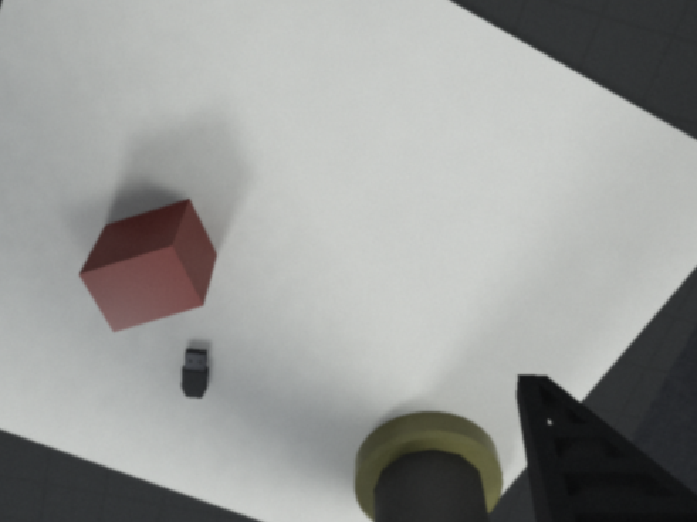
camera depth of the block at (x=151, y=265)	15.6 inches.
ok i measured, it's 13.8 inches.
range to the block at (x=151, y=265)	13.8 inches.
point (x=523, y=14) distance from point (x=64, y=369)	11 inches.
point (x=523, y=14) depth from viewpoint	13.5 inches.
